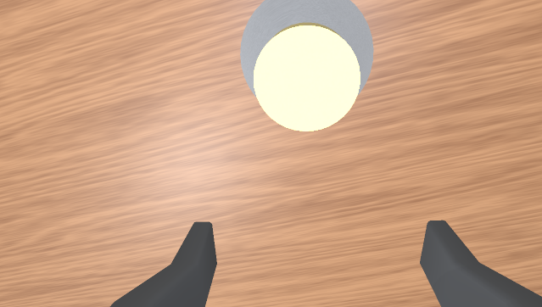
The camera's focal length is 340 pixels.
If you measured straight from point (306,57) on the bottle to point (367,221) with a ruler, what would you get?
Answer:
I'd say 0.216 metres.
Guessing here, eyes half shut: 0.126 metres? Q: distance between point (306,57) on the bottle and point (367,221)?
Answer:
It's about 0.216 metres.
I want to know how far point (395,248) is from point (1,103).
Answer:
Somewhere around 0.332 metres.
